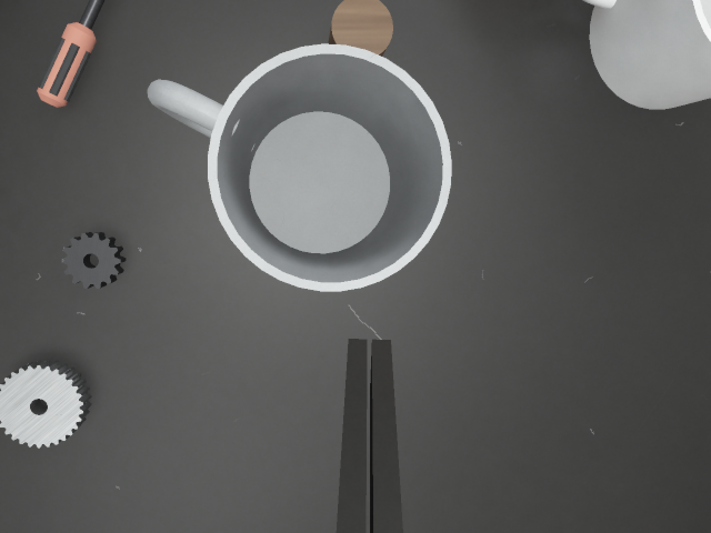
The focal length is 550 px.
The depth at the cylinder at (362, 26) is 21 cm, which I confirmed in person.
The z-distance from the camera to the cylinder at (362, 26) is 21 cm.
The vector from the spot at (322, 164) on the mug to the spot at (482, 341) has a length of 11 cm.
